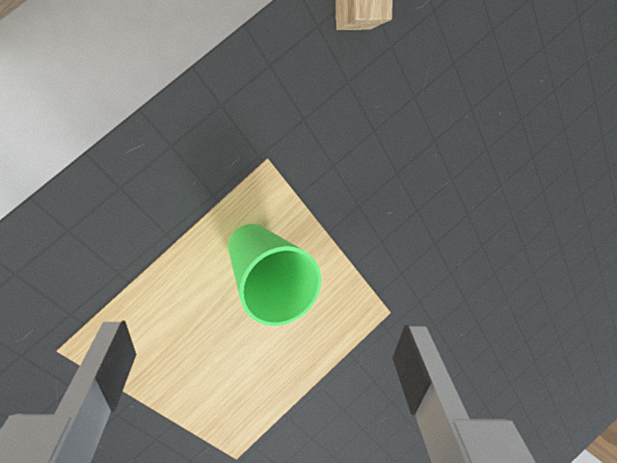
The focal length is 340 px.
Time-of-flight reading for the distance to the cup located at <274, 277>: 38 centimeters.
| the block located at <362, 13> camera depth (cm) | 34 |
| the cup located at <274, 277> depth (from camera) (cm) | 38 |
